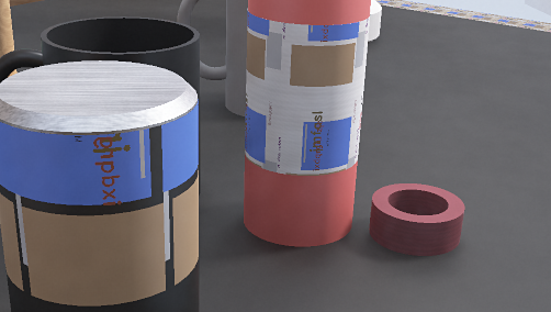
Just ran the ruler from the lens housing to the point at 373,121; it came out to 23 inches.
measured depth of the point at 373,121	23 inches.
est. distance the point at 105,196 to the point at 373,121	13.9 inches.
